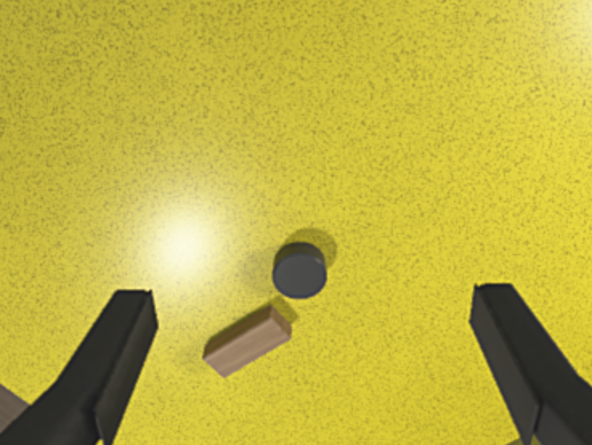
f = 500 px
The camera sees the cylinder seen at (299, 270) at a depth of 0.394 m.
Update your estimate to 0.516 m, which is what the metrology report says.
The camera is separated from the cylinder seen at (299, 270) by 0.516 m.
